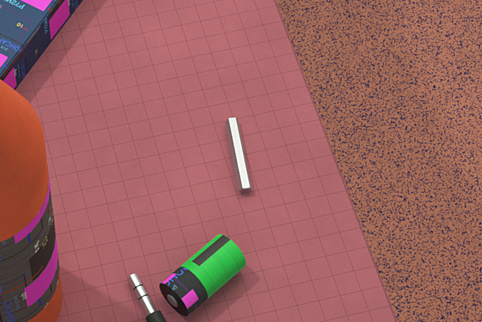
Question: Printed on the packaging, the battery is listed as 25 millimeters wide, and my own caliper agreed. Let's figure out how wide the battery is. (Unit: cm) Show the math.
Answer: True size = 2.5 cm (given)
Answer: 2.5 cm
